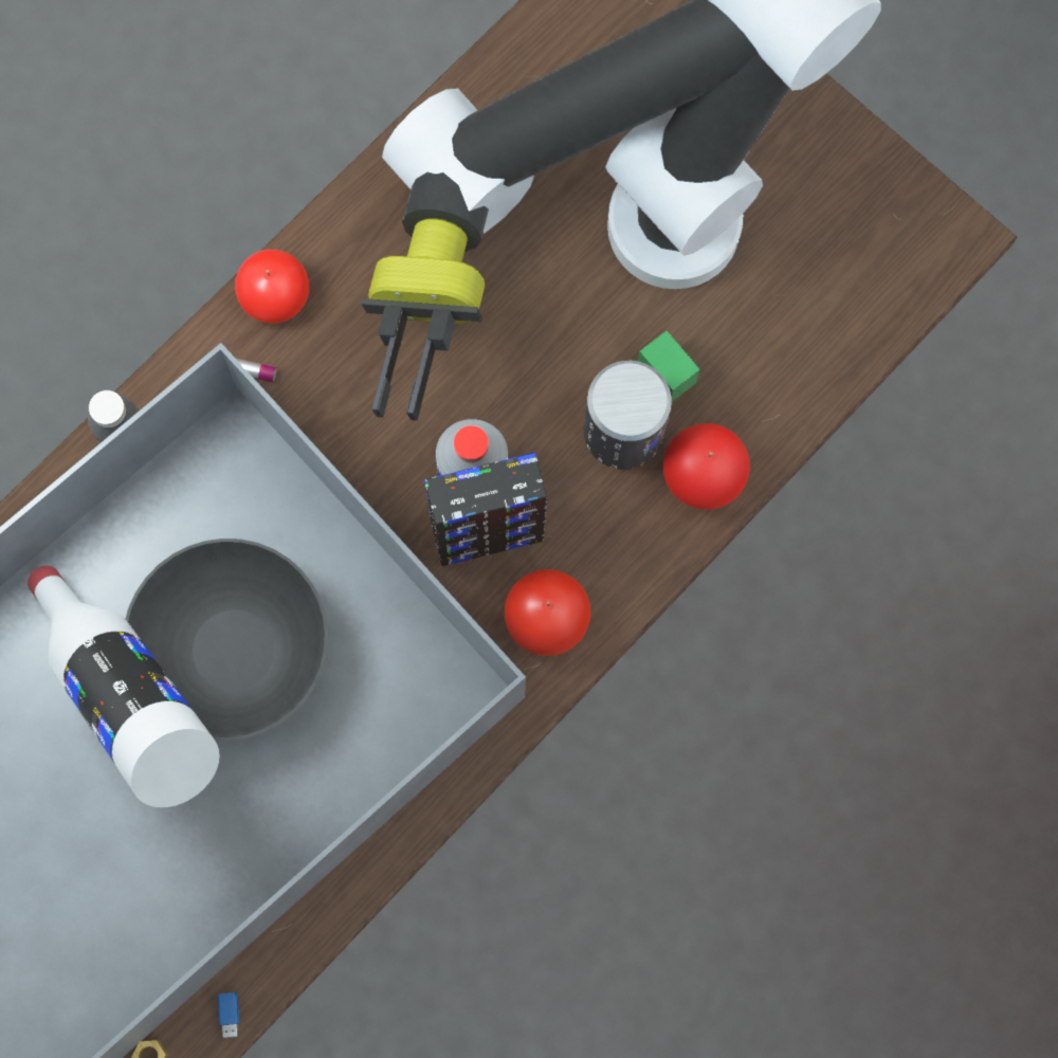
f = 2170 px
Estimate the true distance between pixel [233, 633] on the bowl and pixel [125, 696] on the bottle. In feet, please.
0.7 feet.
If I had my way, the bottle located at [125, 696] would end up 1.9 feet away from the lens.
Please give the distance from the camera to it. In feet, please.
5.8 feet.
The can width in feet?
0.2 feet.
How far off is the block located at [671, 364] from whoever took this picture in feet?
6.5 feet.
